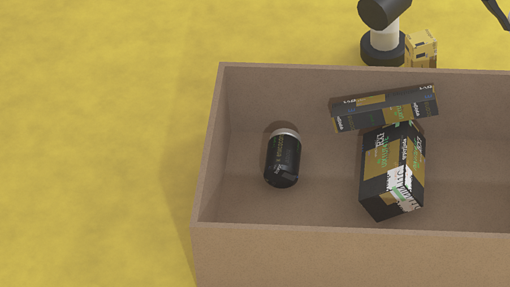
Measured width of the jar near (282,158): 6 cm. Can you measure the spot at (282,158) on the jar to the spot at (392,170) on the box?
20 cm
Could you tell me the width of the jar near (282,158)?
6 cm
